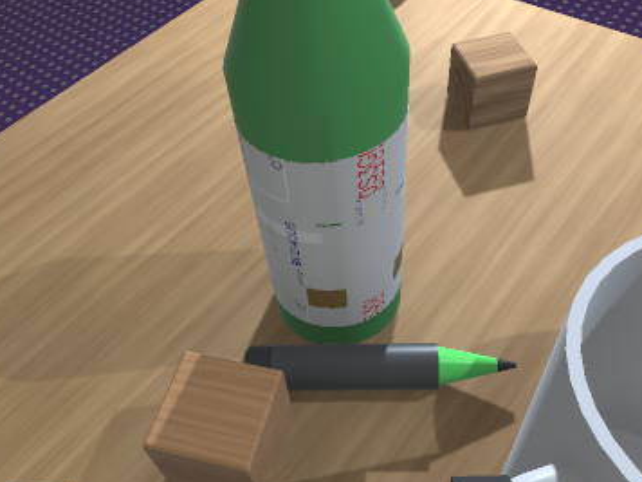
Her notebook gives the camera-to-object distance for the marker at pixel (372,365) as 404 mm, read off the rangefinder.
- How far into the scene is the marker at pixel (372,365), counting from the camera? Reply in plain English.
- You said it's 404 mm.
